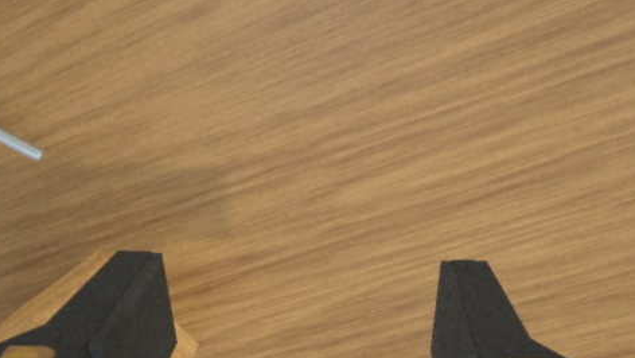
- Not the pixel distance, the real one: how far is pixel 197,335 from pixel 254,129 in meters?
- 0.081 metres
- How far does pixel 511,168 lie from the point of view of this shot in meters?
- 0.136 metres
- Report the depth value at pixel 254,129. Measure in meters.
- 0.142 metres
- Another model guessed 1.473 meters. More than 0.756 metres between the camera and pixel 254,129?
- No
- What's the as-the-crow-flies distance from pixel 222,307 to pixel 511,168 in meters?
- 0.103 metres
